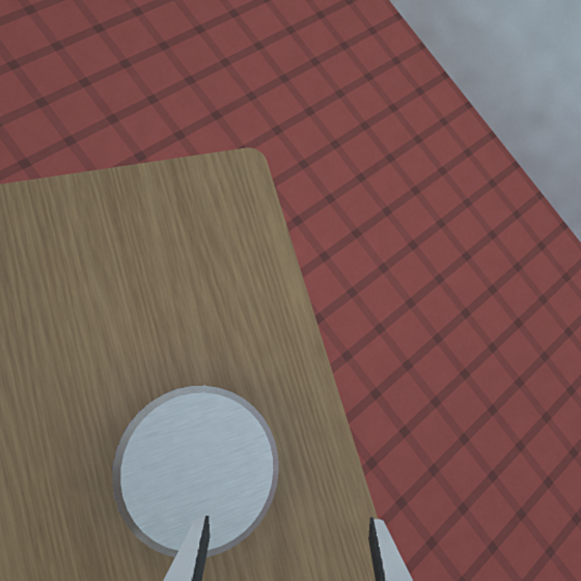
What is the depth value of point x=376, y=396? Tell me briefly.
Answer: That's 34.2 centimetres.
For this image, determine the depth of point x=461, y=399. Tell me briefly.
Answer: Its depth is about 35.7 centimetres.
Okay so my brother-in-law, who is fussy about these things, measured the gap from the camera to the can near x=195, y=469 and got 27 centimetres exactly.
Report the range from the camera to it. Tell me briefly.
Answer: Using the given value, 27 centimetres.
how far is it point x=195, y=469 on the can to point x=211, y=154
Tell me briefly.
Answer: It comes to 20.1 centimetres.
